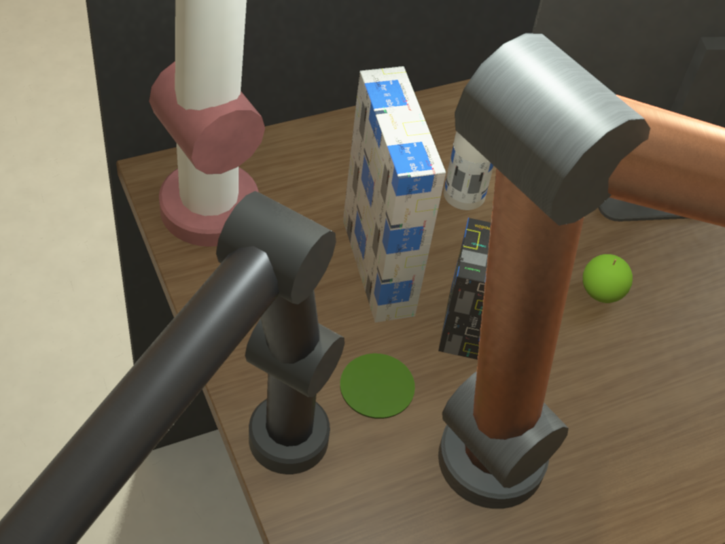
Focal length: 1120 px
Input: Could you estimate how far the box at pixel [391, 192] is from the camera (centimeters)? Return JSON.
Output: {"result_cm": 130.4}
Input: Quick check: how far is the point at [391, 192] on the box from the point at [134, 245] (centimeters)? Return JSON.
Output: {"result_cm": 61.9}
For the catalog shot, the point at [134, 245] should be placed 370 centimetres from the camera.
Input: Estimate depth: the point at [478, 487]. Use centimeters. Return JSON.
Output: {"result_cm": 130.8}
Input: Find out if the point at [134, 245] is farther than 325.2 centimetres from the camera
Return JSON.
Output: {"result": false}
